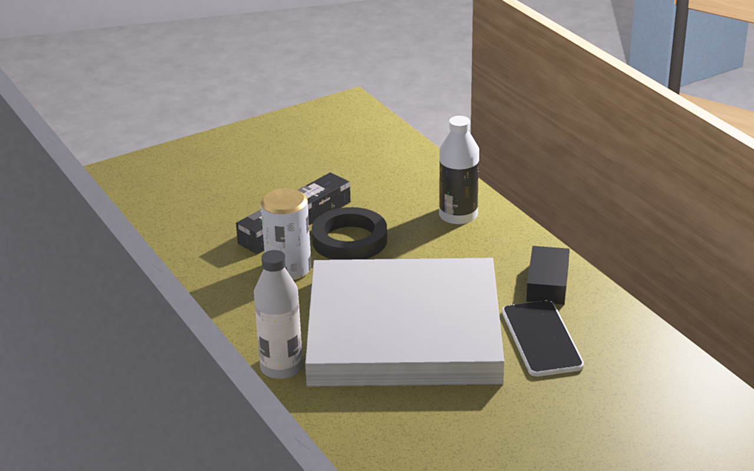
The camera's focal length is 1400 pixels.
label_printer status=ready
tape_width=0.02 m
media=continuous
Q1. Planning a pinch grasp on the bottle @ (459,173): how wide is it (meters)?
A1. 0.06 m

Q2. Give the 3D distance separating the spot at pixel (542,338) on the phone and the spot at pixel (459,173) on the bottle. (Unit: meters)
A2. 0.33 m

